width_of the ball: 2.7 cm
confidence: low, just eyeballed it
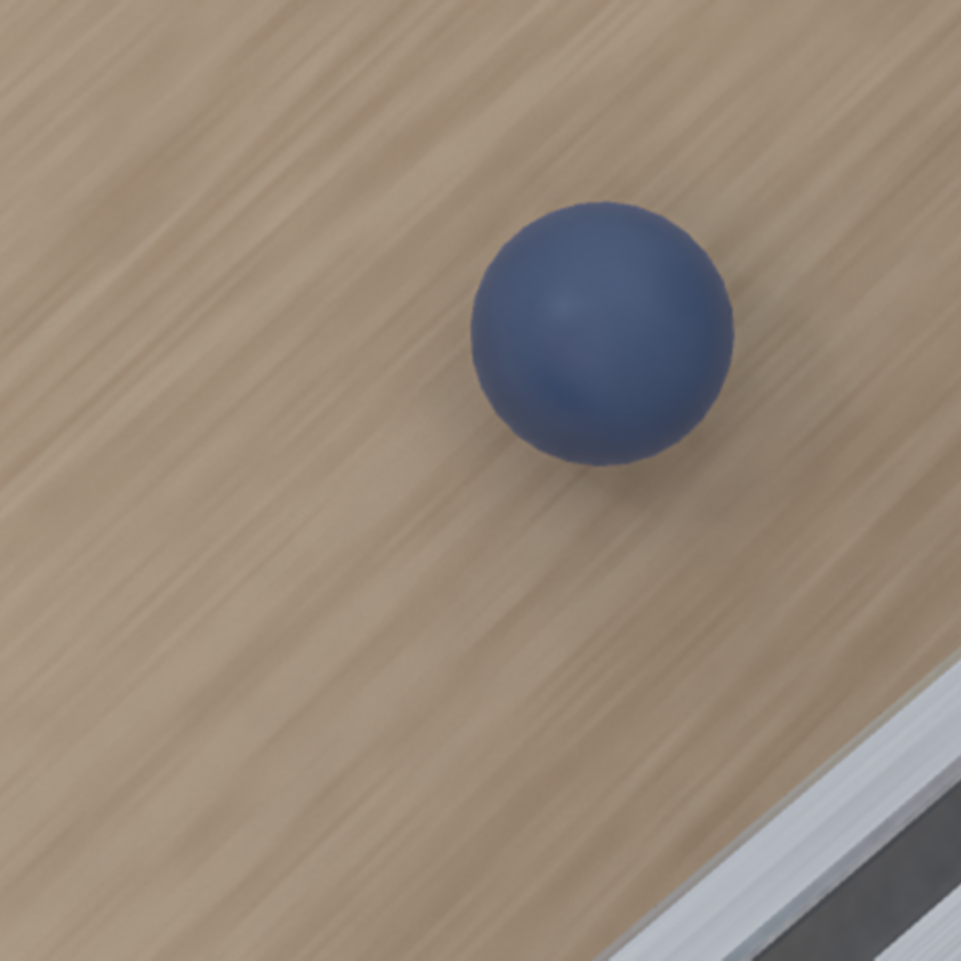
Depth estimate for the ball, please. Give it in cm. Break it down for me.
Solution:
Actual size ≈ 4.2 cm
Endpoints: (471, 334), (733, 334)
Apparent size = 733 - 471 = 262 px
Focal length ≈ 2600 px
Distance from the camera = focal length · actual size / apparent size = 2600 · 4.2 / 262 = 41.7 cm
